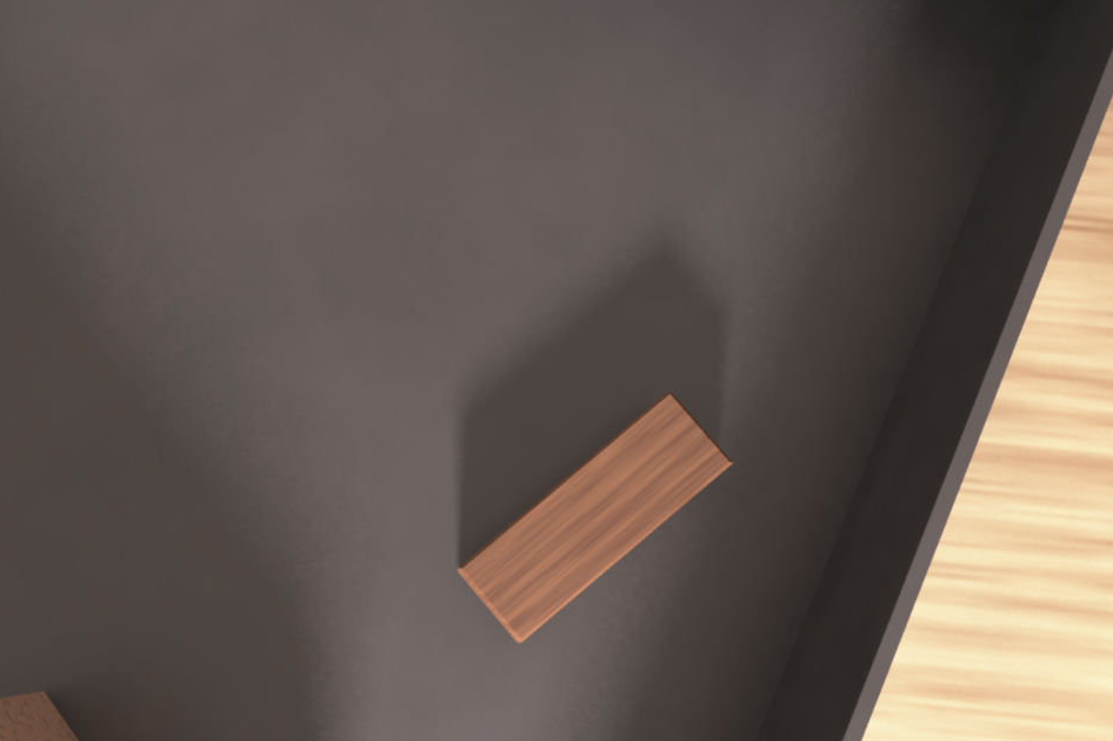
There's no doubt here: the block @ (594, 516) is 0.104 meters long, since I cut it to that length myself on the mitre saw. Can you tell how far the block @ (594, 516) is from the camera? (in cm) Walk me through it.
Physical span = 10.4 cm (from the question)
Opposite edges: (488, 606), (701, 427)
Span in pixels = √((701 - 488)² + (606 - 427)²) = 278 px
Focal length ≈ 1120 px
Depth = focal length · physical span / span in pixels = 1120 · 10.4 / 278 = 41.9 cm
